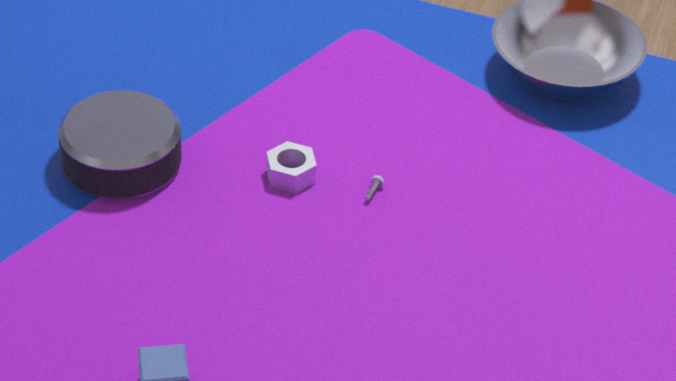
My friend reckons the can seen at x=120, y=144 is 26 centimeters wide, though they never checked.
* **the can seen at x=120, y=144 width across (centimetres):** 8
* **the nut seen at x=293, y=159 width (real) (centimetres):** 3
